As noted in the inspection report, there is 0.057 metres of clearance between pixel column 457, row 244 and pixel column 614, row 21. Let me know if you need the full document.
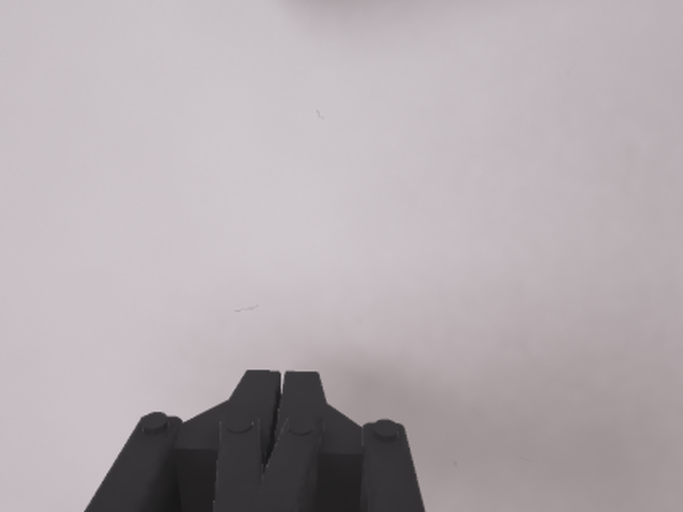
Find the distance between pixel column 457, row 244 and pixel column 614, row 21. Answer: That's given as 0.057 metres.
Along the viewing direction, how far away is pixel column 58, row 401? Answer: 0.142 metres.
